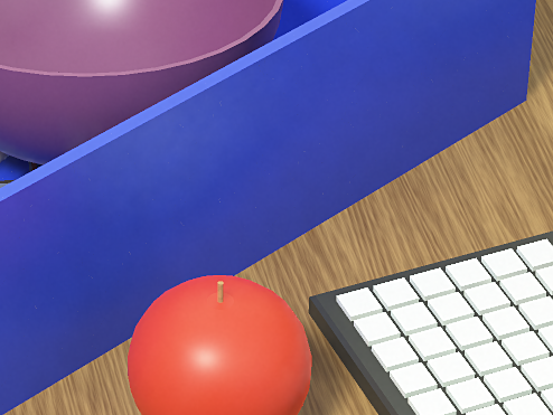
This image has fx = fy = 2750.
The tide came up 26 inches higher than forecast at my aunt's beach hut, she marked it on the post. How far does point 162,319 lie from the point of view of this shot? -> about 46.8 inches
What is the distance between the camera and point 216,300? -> about 46.8 inches
